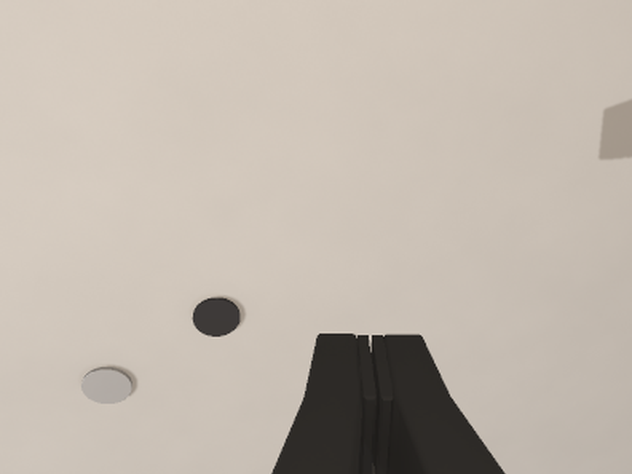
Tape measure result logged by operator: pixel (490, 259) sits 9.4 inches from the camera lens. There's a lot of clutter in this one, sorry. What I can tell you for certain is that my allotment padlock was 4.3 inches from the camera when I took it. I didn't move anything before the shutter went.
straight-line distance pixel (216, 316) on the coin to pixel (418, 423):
6 inches
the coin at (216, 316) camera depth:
9.1 inches
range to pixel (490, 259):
9.4 inches
